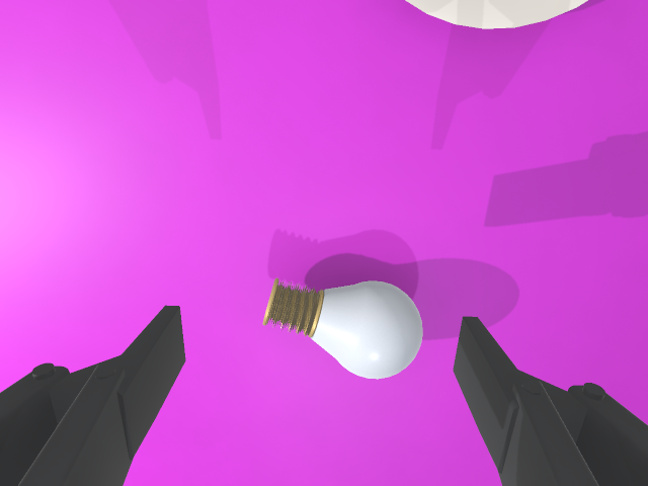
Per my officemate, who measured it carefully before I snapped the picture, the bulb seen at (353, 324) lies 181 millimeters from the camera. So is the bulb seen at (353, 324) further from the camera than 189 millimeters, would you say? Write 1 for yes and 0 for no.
0
